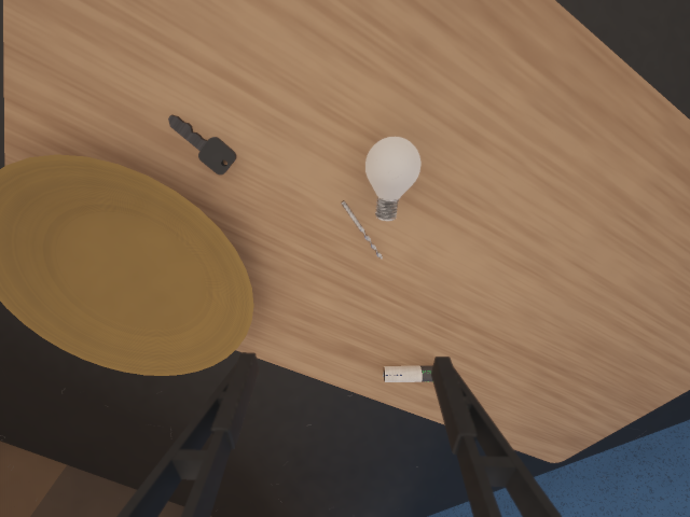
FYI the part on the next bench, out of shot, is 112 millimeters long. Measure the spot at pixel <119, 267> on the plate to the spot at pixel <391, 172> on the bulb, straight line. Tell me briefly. I get 213 millimeters.
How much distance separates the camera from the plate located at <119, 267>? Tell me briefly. It's about 233 millimeters away.
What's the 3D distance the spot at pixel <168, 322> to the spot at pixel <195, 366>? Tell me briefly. It's about 45 millimeters.
